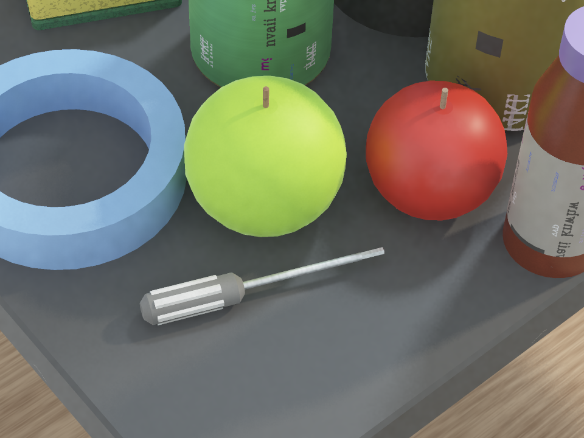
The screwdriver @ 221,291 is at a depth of 0.62 m.
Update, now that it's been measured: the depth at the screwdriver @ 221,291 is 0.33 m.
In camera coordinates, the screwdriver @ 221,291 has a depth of 0.33 m.
